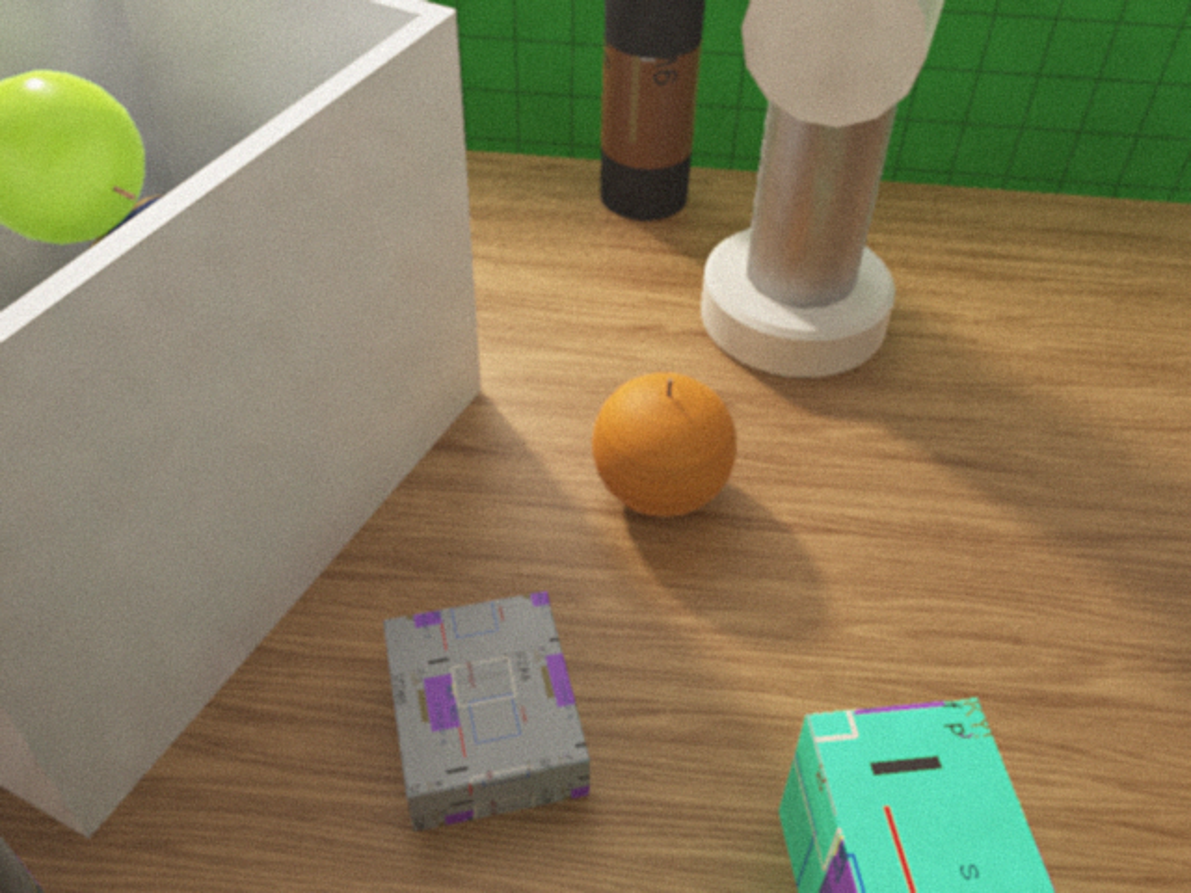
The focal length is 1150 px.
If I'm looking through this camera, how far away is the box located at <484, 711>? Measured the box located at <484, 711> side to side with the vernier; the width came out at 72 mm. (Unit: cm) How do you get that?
Real span ≈ 7.2 cm (from the question)
Edge pixels: (398, 726), (571, 691)
Apparent span = √((571 − 398)² + (726 − 691)²) = 177 px
Distance = focal length × real span / apparent span = 1150 × 7.2 / 177 = 46.8 cm
